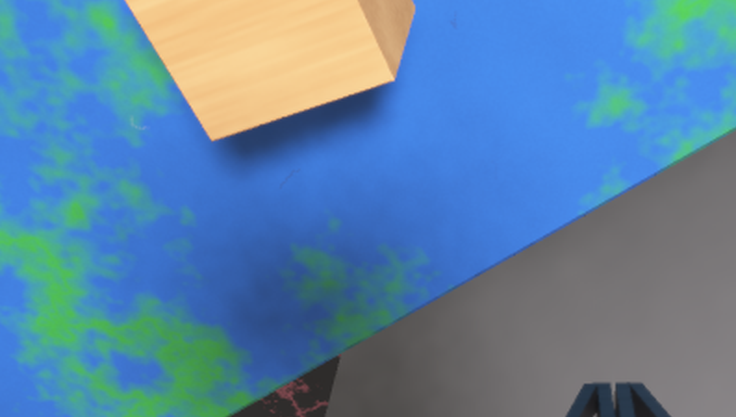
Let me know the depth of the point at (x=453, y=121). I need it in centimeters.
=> 21 cm.
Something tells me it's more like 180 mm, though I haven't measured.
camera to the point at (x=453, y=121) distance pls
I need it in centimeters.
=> 21 cm.
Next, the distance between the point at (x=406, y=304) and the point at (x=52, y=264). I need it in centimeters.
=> 9.4 cm.
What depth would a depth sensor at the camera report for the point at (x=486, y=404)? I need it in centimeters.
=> 70.5 cm.
